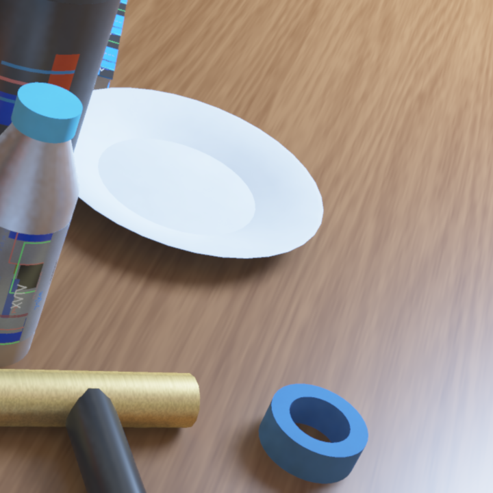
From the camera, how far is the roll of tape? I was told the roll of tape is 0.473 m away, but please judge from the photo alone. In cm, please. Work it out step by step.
Physical span ≈ 4.9 cm
Opposite edges: (267, 410), (359, 456)
Span in pixels = √((359 - 267)² + (456 - 410)²) = 103 px
Focal length ≈ 1270 px
Distance = focal length × physical span / span in pixels = 1270 × 4.9 / 103 = 60.4 cm
